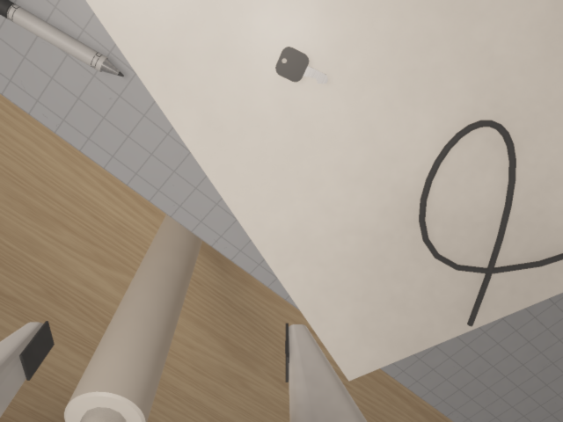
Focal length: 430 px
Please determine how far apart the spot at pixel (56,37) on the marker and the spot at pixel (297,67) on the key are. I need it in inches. 7.1
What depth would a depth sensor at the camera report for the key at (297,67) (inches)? 13.2
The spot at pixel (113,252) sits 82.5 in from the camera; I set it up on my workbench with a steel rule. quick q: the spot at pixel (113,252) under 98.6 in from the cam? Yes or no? Yes
